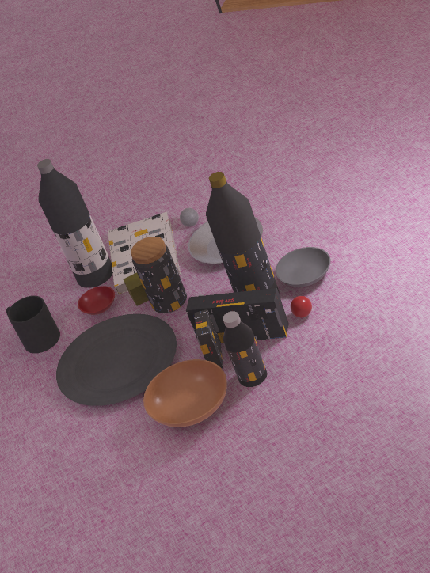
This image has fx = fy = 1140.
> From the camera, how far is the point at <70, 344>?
roughly 2.37 metres
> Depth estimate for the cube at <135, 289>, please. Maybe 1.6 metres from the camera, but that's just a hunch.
roughly 2.4 metres
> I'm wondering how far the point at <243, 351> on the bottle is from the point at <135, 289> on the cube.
roughly 0.4 metres
